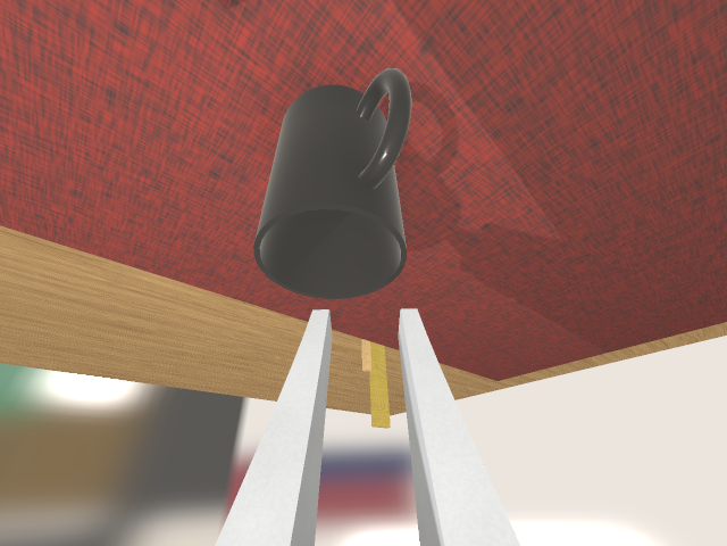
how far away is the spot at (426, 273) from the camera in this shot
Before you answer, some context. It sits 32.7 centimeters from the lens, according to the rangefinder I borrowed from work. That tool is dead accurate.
32.7 centimeters
